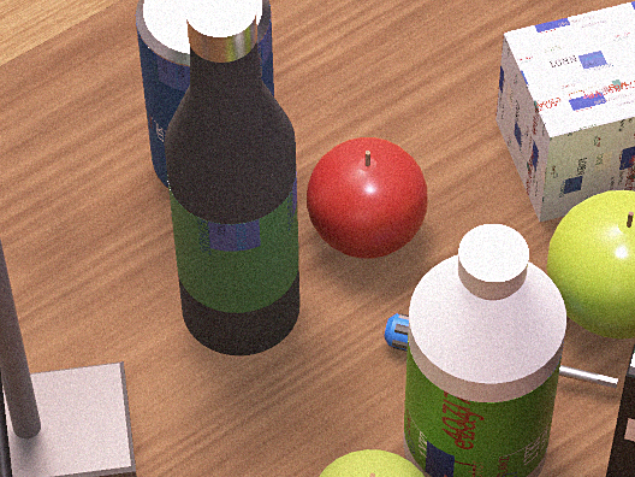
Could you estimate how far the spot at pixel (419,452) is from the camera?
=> 1079 mm
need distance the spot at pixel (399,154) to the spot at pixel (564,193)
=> 90 mm
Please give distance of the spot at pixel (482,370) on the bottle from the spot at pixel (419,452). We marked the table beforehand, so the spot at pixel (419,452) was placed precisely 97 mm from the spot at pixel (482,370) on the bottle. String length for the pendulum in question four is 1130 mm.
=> 97 mm
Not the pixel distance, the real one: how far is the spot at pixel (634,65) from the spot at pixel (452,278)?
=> 210 mm
